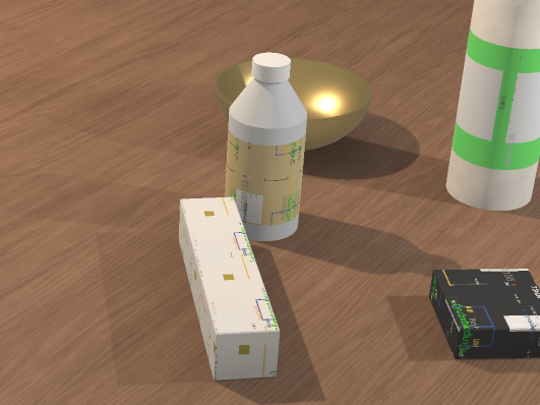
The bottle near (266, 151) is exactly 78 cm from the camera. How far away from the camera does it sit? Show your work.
Distance from the camera = 78.0 cm, as given
So the depth is 78.0 cm.
